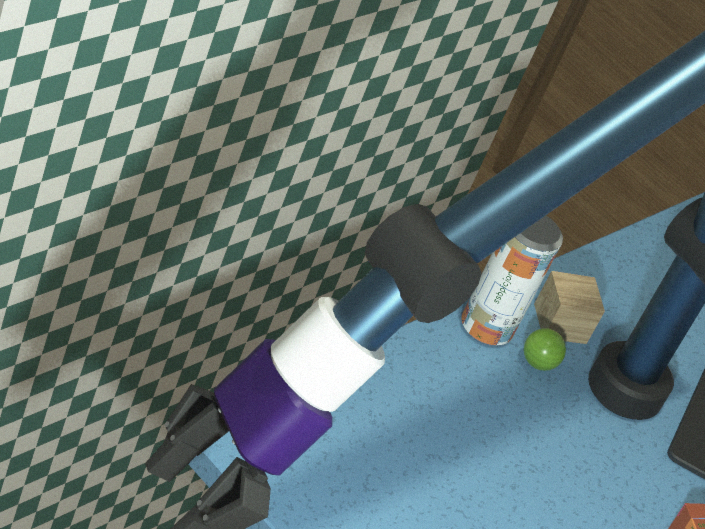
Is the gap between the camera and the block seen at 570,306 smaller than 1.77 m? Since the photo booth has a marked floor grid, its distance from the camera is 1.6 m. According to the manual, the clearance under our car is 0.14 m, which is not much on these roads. yes
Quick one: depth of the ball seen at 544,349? It's 1.57 m away.
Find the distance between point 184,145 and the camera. It's 1.71 m away.
